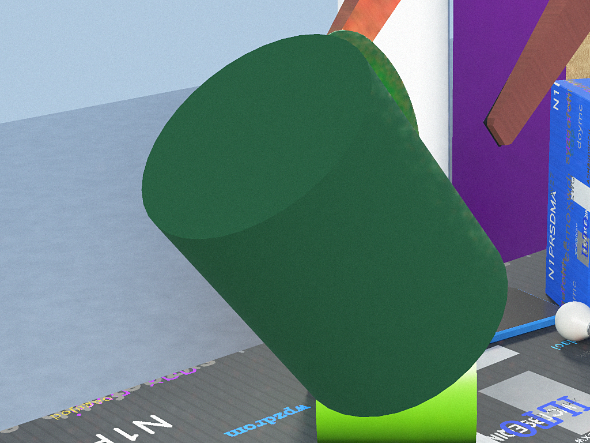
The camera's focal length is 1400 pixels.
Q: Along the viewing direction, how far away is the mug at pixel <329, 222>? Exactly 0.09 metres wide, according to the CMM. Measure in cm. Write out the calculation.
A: Actual size = 9.0 cm (from the question)
Edges: (239, 315), (424, 145)
Size in pixels = √((424 - 239)² + (315 - 145)²) = 251 px
Distance = focal length · actual size / size in pixels = 1400 · 9.0 / 251 = 50.2 cm
